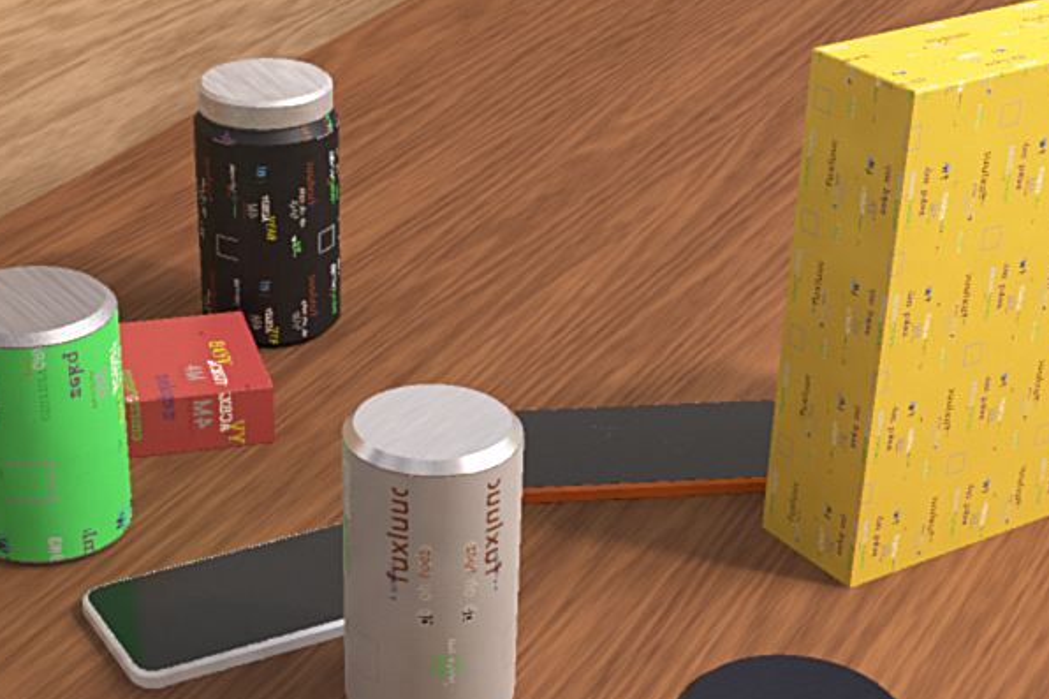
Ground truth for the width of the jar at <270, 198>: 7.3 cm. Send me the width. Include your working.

True size: about 7.3 cm (from the question)
Answer: 7.3 cm
